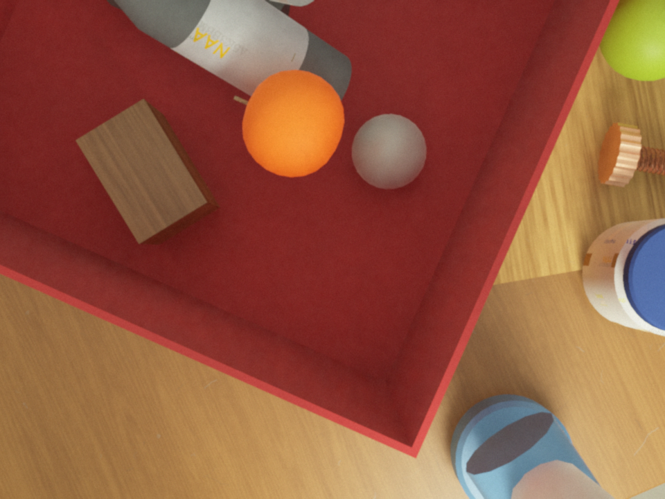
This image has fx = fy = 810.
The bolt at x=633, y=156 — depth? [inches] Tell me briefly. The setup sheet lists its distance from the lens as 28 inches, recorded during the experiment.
That's 28 inches.

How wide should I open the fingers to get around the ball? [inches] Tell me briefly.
2.5 inches wide.

